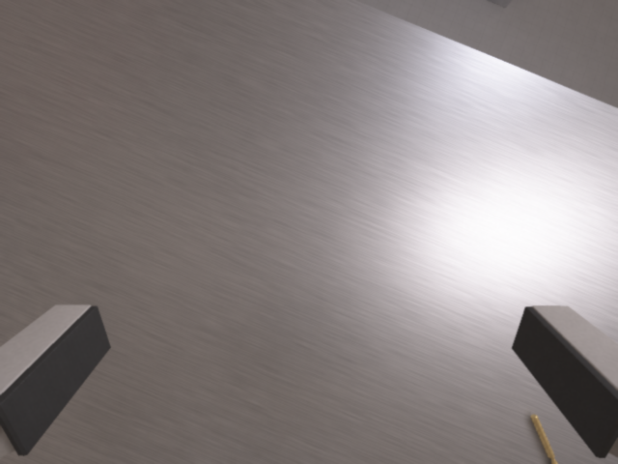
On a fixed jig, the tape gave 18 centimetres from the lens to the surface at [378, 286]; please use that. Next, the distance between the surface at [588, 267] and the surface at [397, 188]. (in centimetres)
Straight line: 12.2 centimetres.
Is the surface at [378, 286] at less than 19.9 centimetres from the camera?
yep
